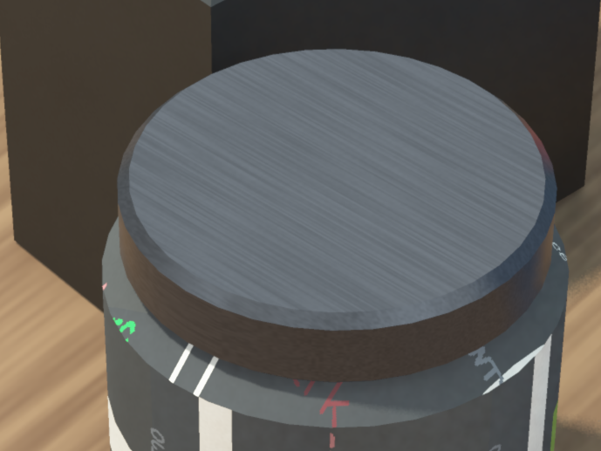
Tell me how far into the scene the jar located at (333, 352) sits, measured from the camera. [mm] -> 471 mm
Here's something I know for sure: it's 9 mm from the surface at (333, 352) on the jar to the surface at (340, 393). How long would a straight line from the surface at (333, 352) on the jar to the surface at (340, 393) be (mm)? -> 9 mm
